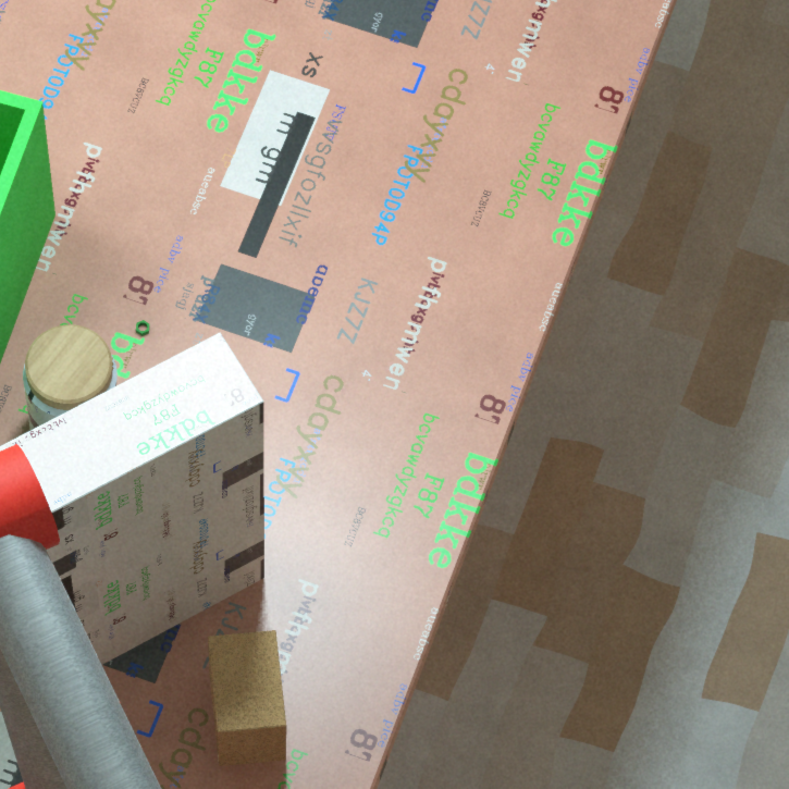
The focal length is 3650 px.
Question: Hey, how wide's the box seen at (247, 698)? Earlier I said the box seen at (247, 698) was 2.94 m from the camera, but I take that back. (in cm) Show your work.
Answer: Depth ≈ 245.1 cm
Opposite edges: (212, 701), (282, 694)
Size in pixels = √((282 − 212)² + (701 − 694)²) = 70 px
Physical size = depth × size in pixels ÷ focal length = 245.1 × 70 ÷ 3650 = 4.7 cm
